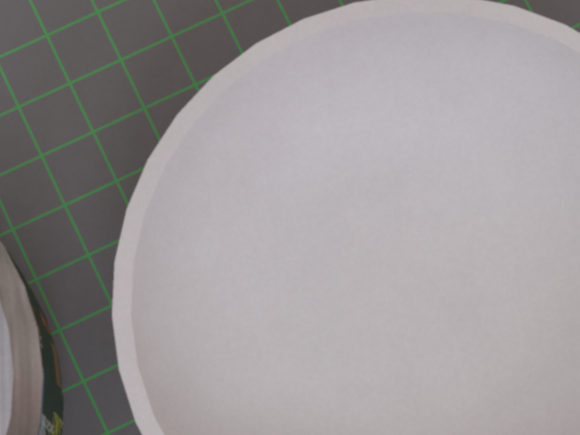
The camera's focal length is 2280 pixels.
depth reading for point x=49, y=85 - 0.401 m
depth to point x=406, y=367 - 0.384 m
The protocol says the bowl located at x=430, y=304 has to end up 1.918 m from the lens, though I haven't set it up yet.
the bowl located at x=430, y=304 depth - 0.386 m
